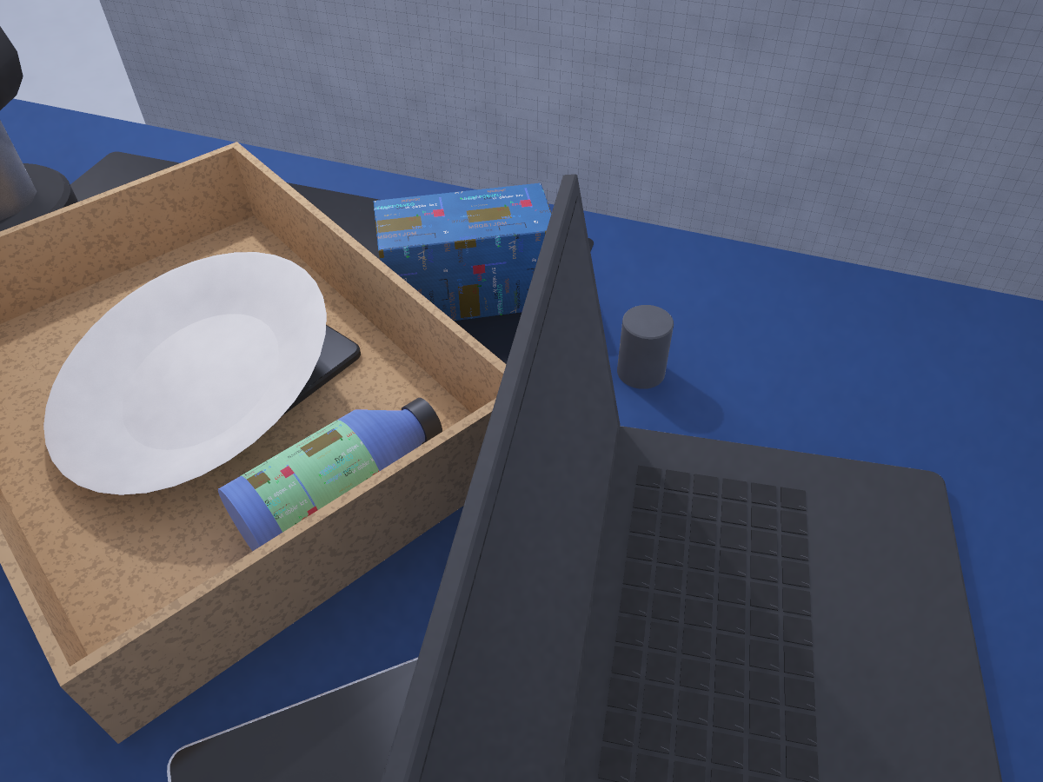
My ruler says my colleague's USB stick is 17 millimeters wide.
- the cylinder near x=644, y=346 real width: 35 millimeters.
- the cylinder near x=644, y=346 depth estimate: 588 millimeters.
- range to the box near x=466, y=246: 622 millimeters.
